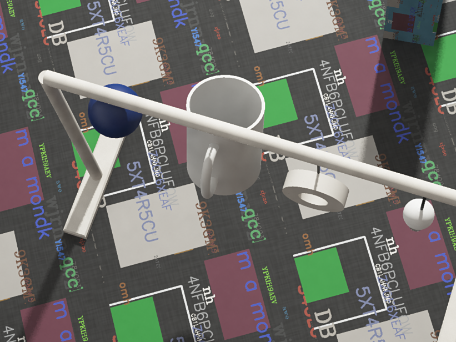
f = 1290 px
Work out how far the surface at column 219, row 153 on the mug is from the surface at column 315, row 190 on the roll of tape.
That's roughly 0.11 m.
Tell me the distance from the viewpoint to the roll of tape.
Roughly 1.3 m from the viewpoint.
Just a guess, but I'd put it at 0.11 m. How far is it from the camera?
It's roughly 1.3 m from the lens.
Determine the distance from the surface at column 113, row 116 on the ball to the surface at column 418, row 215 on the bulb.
approx 0.33 m
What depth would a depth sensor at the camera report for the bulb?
Its depth is about 1.31 m.
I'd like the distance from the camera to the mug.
Maybe 1.33 m.
